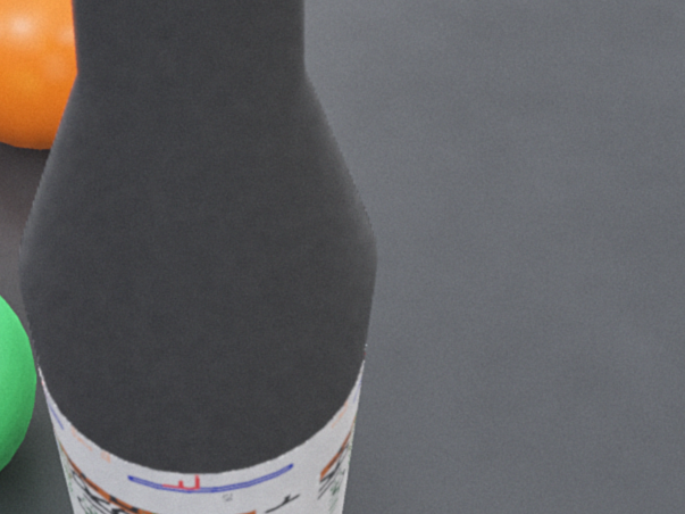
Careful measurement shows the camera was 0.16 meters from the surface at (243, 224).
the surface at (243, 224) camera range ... 0.16 meters
